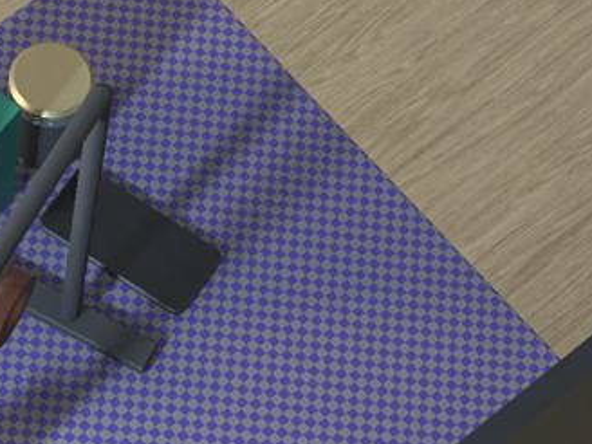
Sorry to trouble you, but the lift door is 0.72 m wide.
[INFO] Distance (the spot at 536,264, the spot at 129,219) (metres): 1
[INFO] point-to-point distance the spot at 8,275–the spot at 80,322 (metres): 0.38
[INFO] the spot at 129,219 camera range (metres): 2.8
